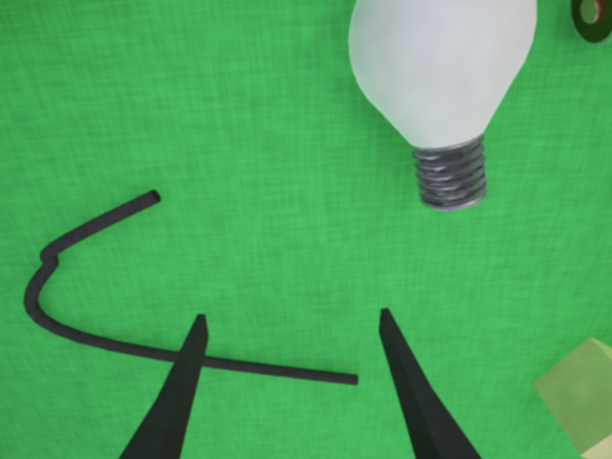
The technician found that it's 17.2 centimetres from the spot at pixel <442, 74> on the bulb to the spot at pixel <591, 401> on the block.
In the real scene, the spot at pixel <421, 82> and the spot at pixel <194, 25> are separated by 7.5 centimetres, point to point.
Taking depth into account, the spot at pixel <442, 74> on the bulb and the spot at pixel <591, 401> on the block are 17.2 centimetres apart.
